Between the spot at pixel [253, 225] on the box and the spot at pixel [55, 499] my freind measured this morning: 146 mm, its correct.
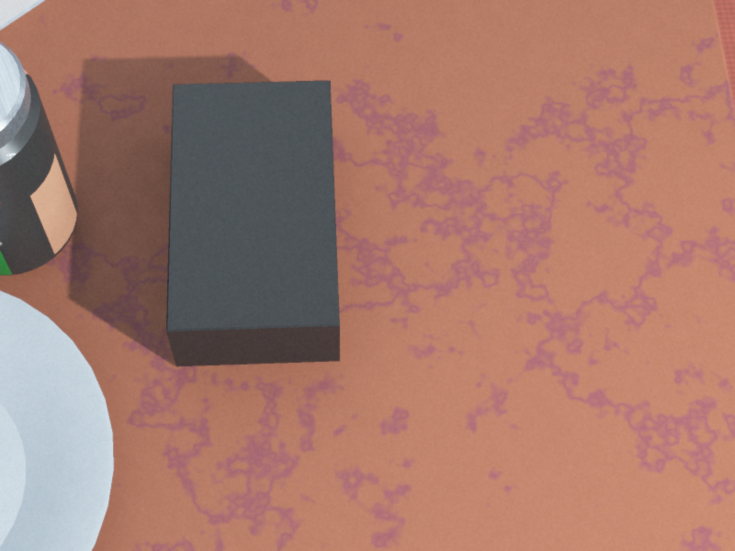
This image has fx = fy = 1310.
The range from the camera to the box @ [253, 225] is 585 mm.
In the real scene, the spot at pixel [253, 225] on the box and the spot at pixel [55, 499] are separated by 146 mm, point to point.
